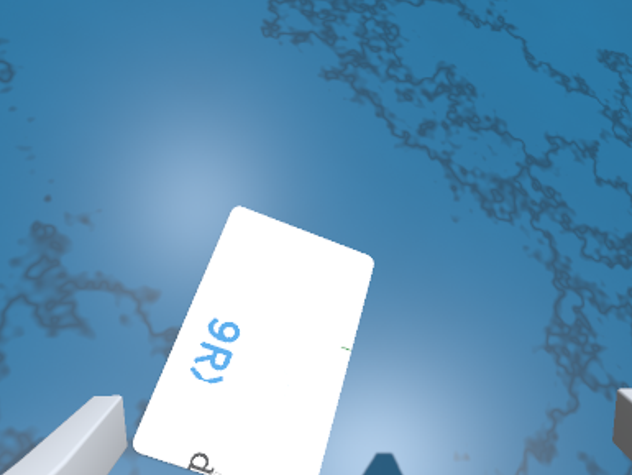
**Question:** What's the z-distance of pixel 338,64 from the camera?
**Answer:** 0.237 m

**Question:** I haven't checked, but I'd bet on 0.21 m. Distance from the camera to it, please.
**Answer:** 0.237 m

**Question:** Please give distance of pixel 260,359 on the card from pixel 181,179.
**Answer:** 0.069 m

